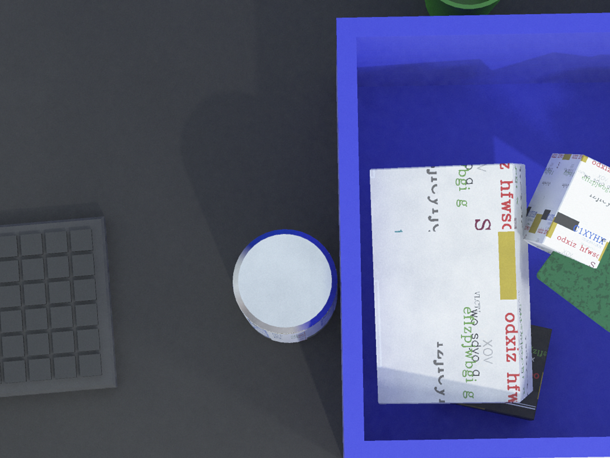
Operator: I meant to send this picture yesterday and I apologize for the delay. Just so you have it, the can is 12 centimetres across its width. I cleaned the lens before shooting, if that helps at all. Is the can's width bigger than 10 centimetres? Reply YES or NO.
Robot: YES
